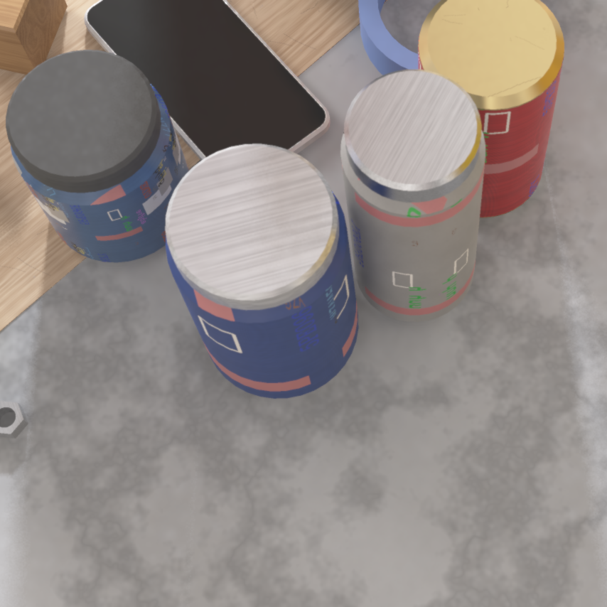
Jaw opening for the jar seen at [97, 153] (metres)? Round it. 0.07 m.
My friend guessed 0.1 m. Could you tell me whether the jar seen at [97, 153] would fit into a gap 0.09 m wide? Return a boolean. True
